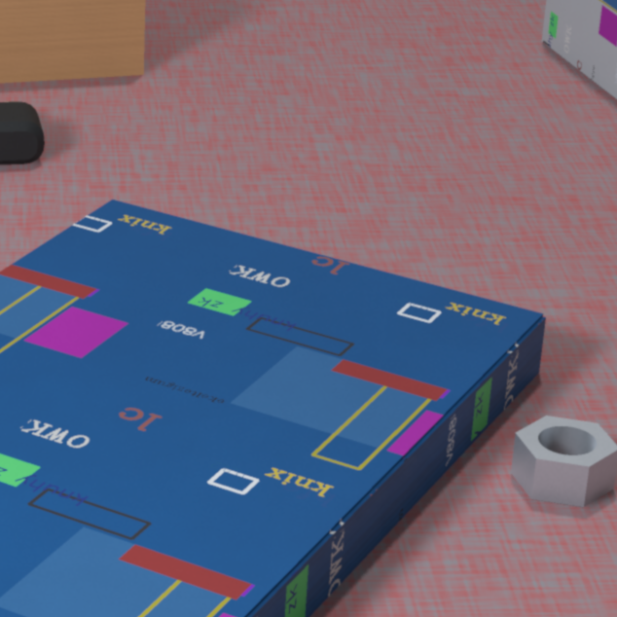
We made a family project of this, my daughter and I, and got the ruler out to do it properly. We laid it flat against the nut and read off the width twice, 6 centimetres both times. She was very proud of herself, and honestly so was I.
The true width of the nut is 6 centimetres.
